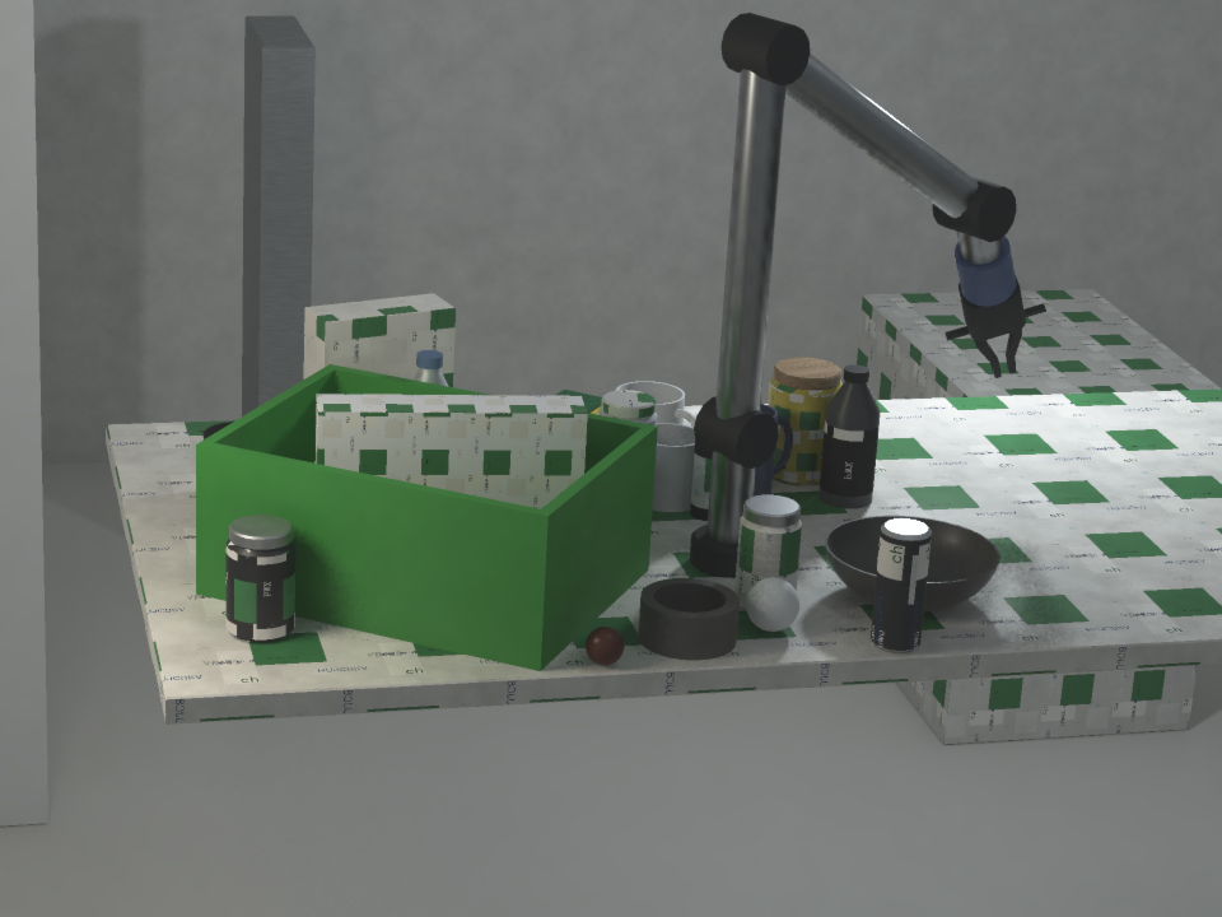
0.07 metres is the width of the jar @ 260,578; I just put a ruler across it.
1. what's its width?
0.07 metres
